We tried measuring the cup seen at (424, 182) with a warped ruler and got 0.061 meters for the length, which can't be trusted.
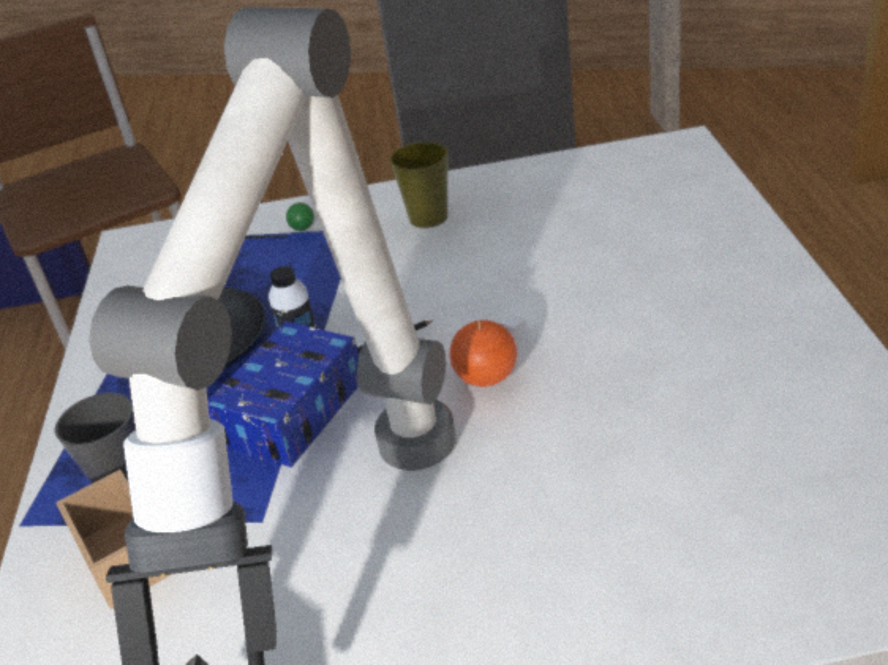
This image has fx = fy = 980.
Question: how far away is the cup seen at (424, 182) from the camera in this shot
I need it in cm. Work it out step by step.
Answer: True span ~ 12.5 cm
Endpoints: (417, 142), (423, 226)
Span in pixels = sqrt((423 - 417)**2 + (226 - 142)**2) = 84 px
Depth = focal length * true span / span in pixels = 980 * 12.5 / 84 = 145.8 cm
